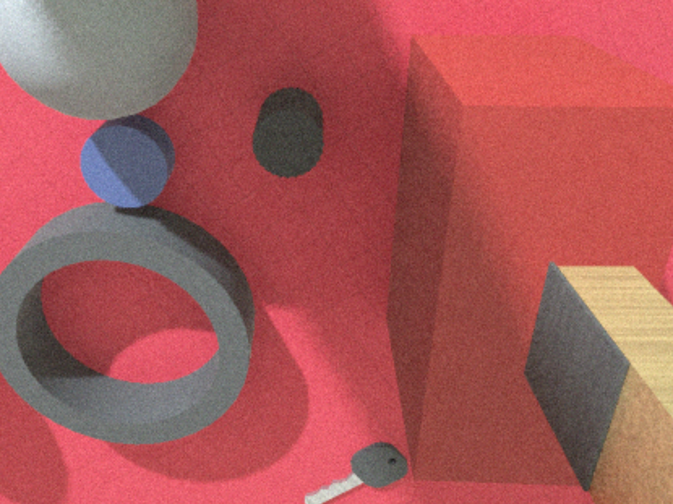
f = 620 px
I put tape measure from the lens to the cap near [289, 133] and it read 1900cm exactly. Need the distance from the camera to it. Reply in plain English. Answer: 1900cm can't be right. It looks like about 18.7cm.
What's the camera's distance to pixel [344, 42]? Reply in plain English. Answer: Somewhere near 20cm.
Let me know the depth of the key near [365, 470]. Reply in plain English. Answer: Roughly 29.1cm from the viewpoint.
